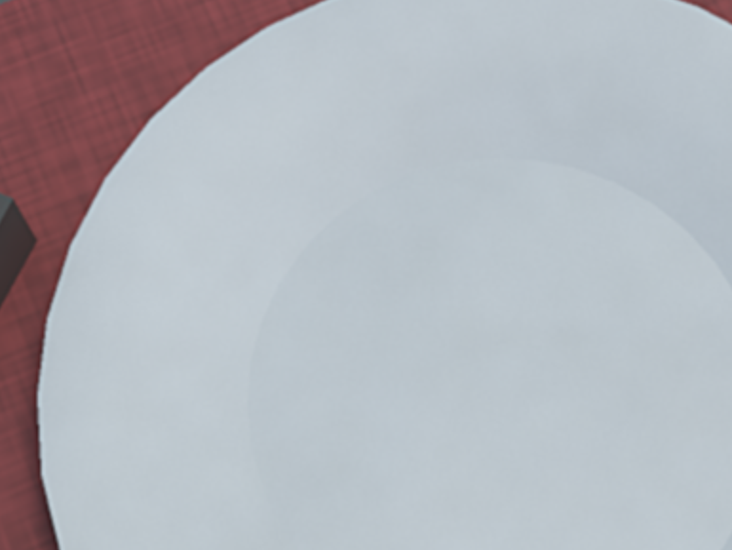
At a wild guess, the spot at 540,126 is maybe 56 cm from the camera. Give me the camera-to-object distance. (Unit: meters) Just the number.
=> 0.406
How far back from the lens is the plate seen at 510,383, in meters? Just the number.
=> 0.385
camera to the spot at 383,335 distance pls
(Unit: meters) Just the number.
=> 0.39
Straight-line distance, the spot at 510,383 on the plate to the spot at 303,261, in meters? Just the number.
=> 0.058
